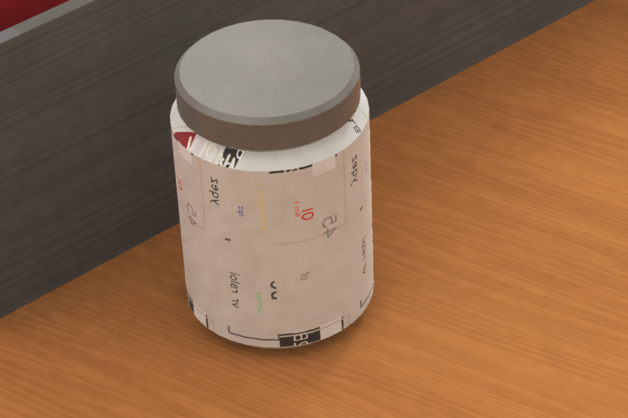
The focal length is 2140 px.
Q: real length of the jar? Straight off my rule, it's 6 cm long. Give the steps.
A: Real span = 6.0 cm, as given
There's nothing to calculate: the length is 6.0 cm.
